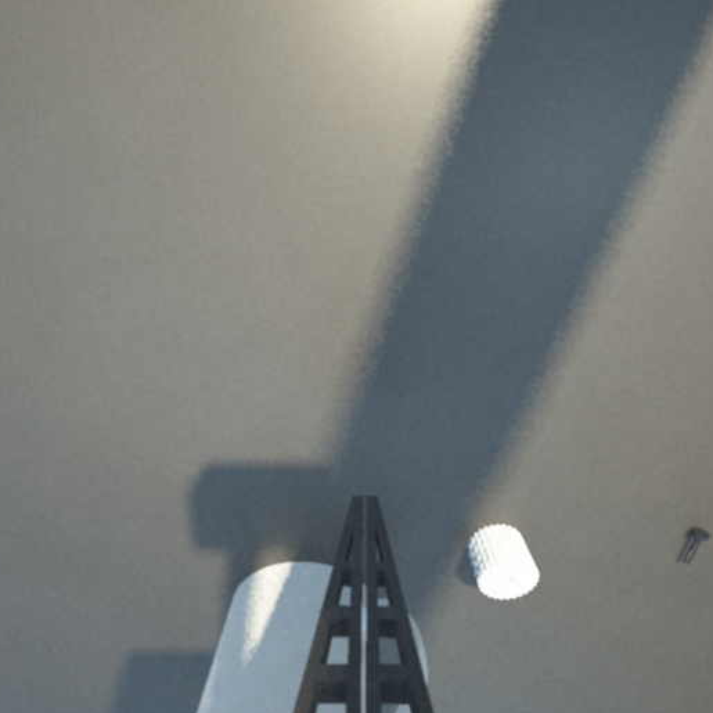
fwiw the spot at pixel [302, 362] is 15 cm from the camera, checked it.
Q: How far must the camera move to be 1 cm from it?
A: 14 cm
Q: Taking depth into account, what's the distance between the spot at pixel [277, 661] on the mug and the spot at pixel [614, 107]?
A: Around 25.8 cm
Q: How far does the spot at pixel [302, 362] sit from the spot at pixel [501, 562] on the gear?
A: Around 14.2 cm
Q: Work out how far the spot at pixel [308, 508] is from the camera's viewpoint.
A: Around 18.6 cm
